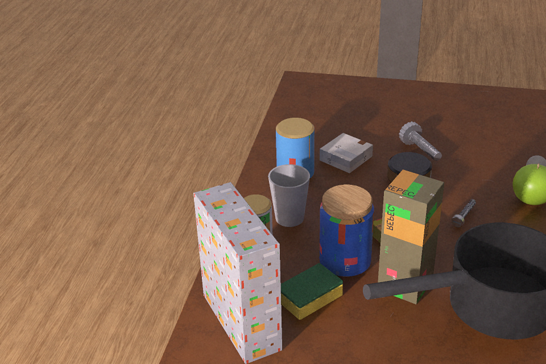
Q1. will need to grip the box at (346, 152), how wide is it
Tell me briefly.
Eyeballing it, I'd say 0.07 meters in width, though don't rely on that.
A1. The box at (346, 152) measures 0.09 meters across.

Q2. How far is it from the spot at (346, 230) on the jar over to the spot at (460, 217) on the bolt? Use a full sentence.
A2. A string stretched from the spot at (346, 230) on the jar to the spot at (460, 217) on the bolt would measure 0.27 meters.

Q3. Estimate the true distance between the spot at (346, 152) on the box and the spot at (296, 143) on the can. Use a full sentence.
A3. Between the spot at (346, 152) on the box and the spot at (296, 143) on the can, the distance is 0.14 meters.

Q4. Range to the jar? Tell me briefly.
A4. The jar sits 1.27 meters from the camera.

